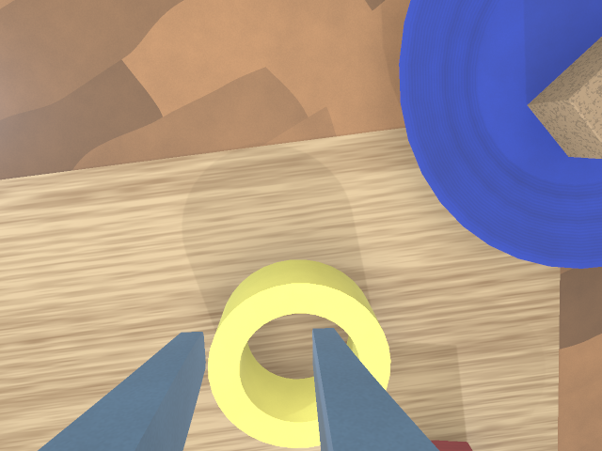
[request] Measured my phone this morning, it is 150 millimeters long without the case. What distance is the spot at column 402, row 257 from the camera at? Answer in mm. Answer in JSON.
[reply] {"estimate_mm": 290}
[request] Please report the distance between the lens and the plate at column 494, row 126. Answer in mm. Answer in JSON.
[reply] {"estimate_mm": 268}
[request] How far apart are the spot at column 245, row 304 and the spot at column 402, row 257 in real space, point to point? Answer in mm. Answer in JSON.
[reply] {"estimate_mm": 119}
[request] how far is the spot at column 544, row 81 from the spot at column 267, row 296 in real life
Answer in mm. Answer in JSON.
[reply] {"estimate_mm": 227}
